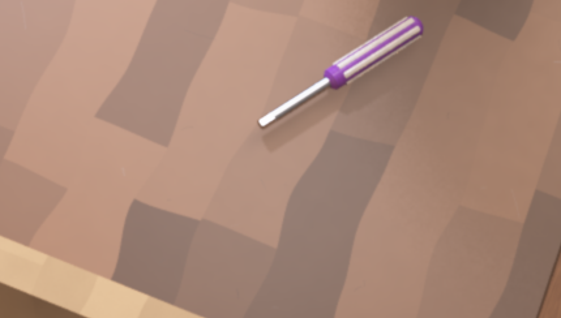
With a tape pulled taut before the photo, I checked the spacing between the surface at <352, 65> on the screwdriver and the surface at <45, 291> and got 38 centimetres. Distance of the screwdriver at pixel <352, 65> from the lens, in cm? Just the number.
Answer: 100.6
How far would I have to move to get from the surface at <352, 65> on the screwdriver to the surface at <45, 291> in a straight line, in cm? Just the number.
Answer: 38
